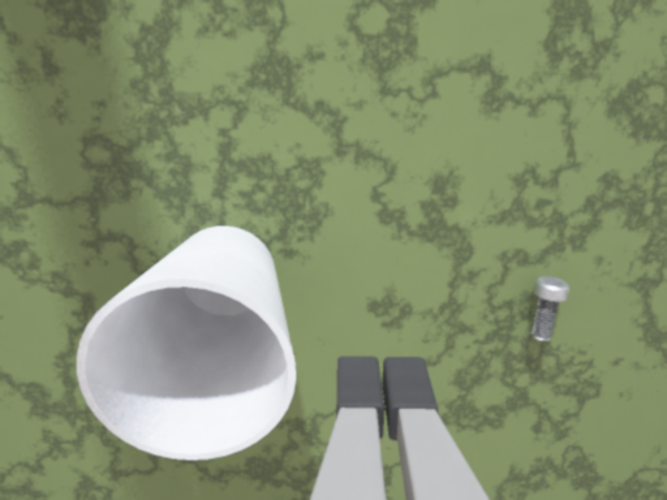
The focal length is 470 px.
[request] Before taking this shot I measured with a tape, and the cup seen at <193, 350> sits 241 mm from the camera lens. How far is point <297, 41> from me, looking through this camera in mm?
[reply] 229 mm
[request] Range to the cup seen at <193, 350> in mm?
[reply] 241 mm
